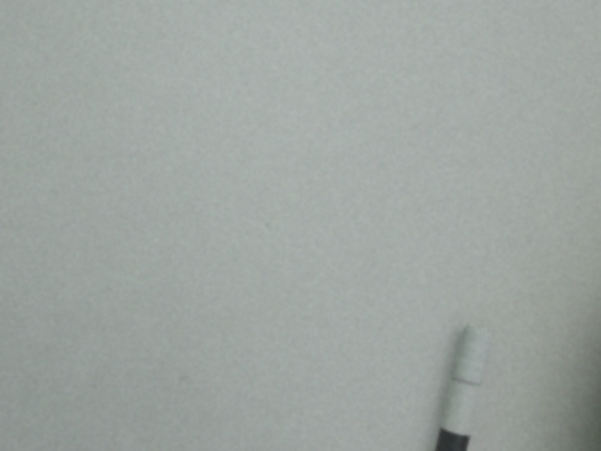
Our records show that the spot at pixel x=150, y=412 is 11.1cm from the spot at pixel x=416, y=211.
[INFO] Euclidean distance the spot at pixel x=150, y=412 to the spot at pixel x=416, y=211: 11.1cm
